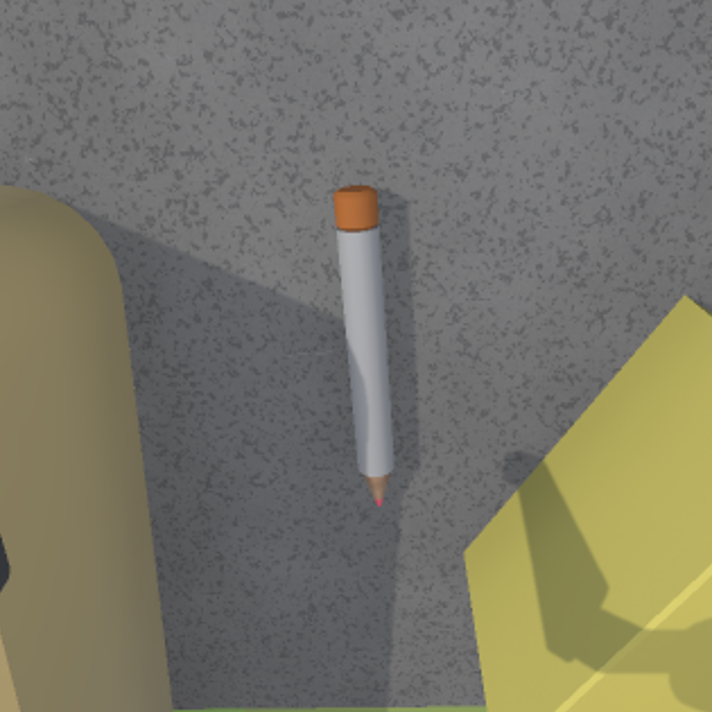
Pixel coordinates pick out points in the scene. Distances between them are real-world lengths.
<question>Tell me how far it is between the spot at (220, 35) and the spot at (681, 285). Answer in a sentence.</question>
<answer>A string stretched from the spot at (220, 35) to the spot at (681, 285) would measure 5.2 inches.</answer>
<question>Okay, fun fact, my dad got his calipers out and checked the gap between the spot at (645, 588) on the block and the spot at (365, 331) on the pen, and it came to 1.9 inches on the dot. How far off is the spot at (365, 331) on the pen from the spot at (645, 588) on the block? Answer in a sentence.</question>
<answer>The spot at (645, 588) on the block and the spot at (365, 331) on the pen are 1.9 inches apart.</answer>
